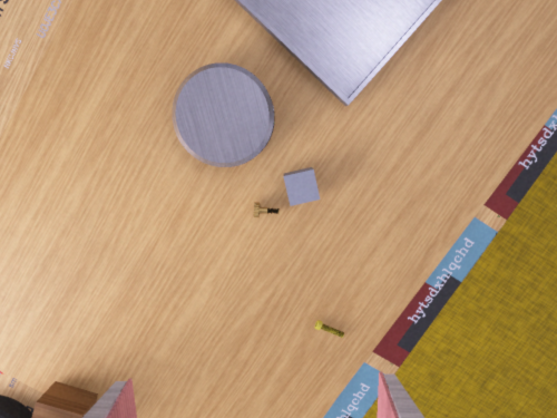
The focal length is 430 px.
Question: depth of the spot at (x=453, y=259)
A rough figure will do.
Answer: It's roughly 42 cm from the lens.

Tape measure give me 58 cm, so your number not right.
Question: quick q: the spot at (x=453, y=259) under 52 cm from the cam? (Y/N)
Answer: N

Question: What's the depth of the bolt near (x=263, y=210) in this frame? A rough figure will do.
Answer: That's 56 cm.

